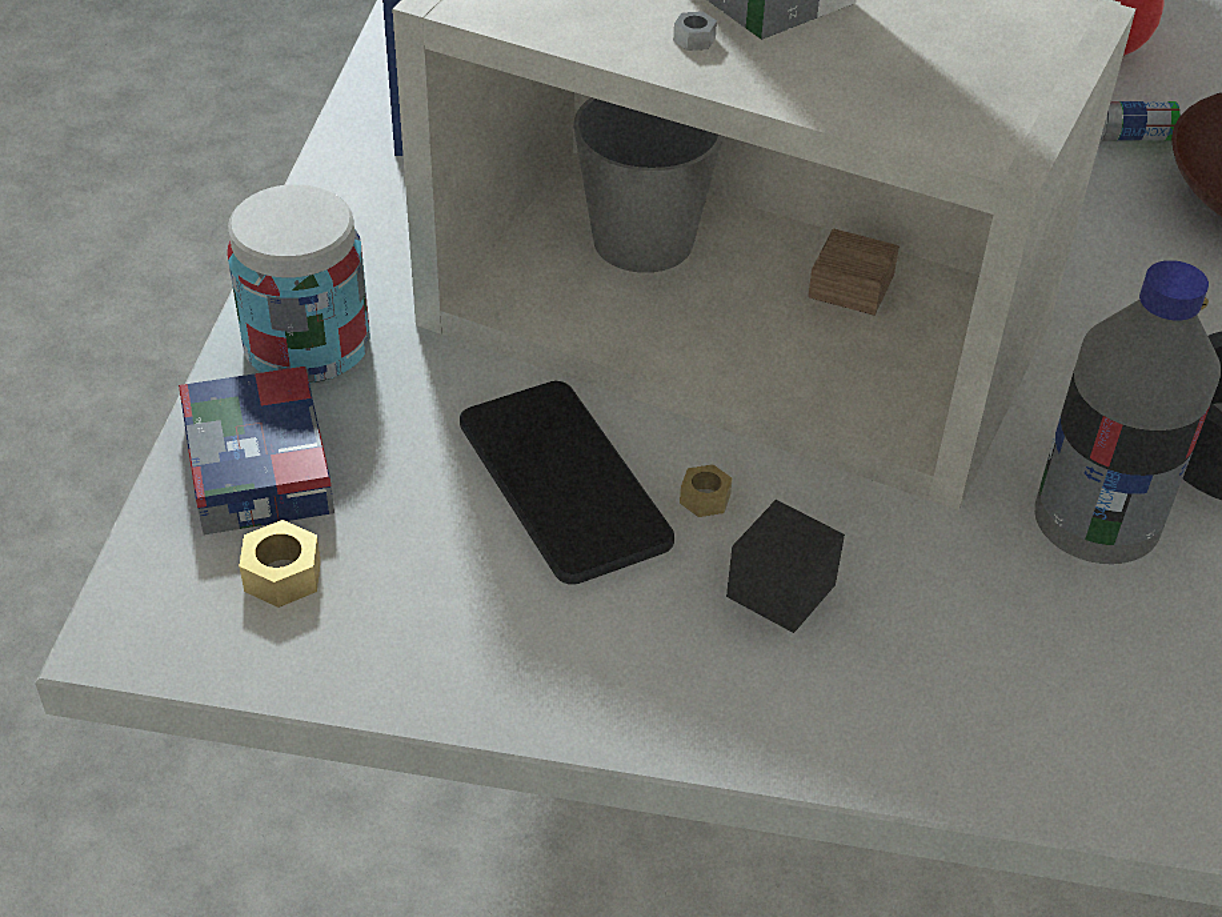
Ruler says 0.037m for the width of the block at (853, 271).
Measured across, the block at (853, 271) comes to 0.037m.
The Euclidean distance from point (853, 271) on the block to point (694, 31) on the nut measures 0.171m.
